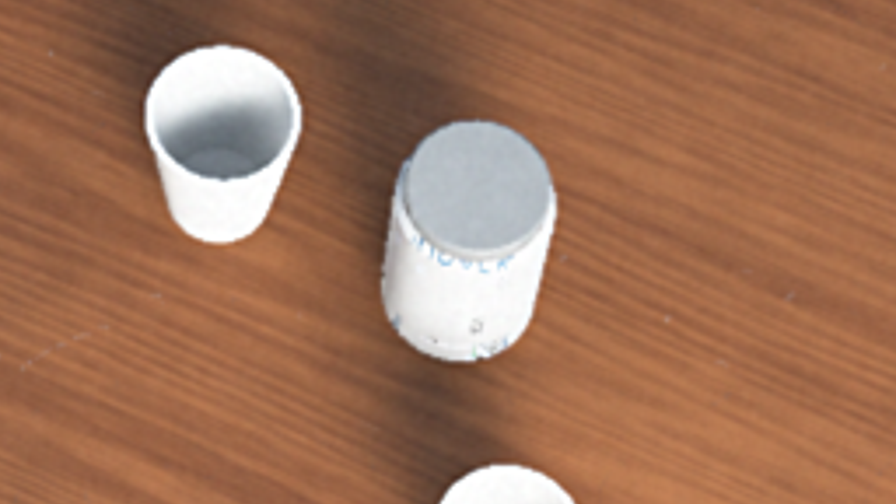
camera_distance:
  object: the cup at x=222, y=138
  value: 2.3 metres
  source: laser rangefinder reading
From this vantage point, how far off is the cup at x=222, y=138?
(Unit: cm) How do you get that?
Depth ≈ 230.0 cm, as given
Answer: 230.0 cm
